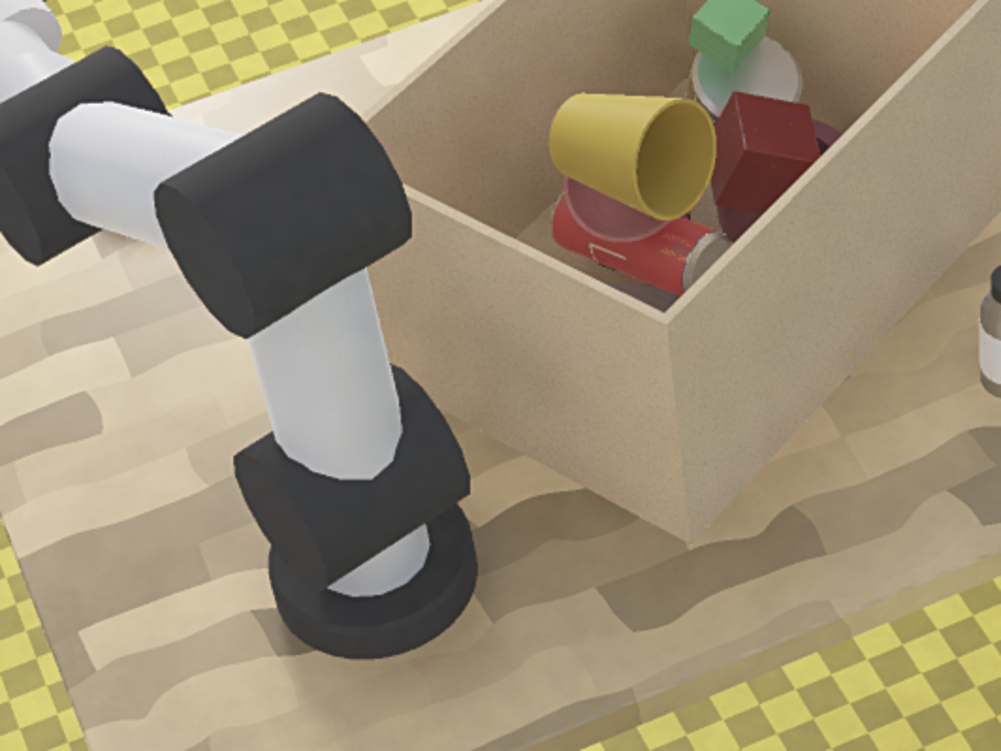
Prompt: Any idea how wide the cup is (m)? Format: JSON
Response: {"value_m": 0.07}

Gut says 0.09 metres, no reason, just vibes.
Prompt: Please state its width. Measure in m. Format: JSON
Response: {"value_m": 0.07}

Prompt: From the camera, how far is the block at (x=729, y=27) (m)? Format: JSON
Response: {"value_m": 2.17}

